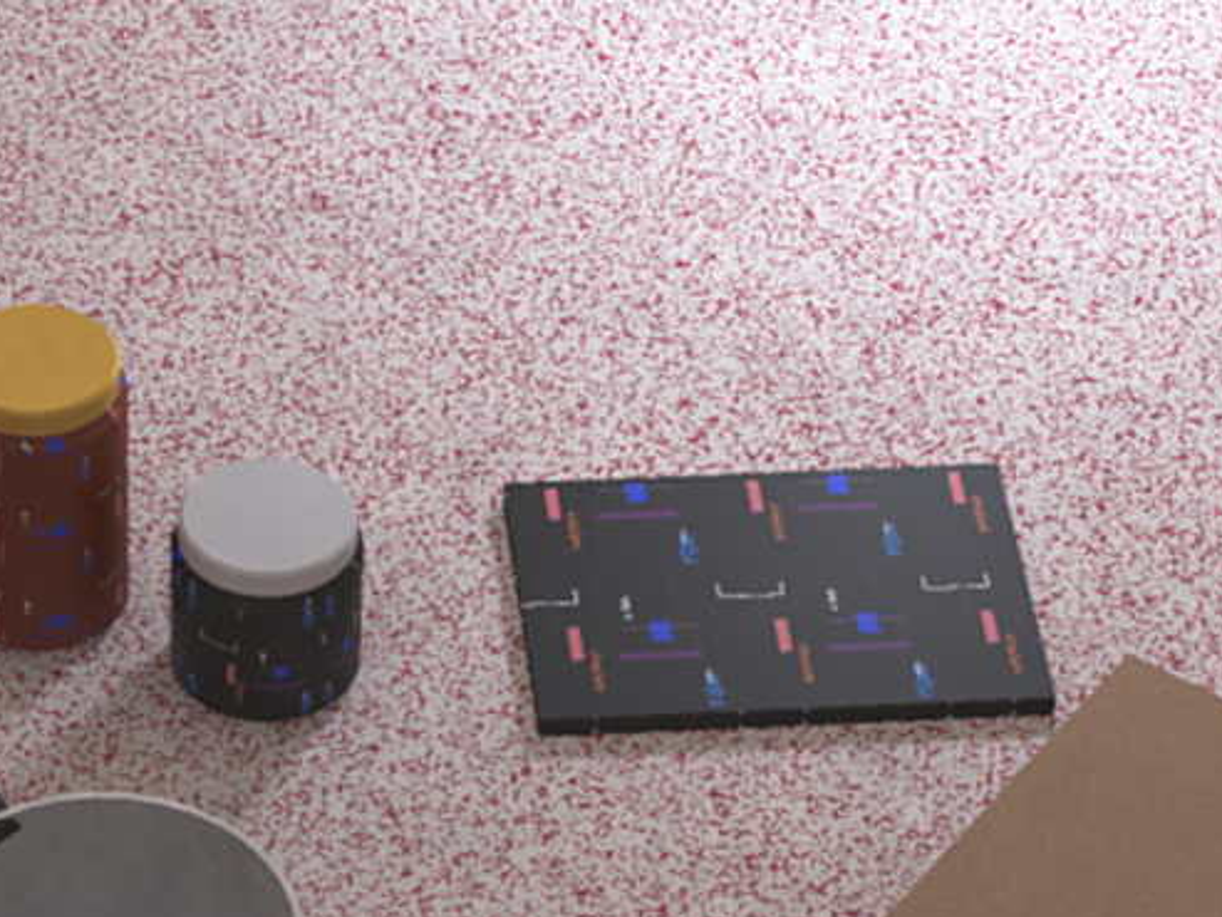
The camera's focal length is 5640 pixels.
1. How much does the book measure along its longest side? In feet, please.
0.8
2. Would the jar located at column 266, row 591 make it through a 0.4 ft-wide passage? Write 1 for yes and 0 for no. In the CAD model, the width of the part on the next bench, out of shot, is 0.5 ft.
1
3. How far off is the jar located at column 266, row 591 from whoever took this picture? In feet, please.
8.3
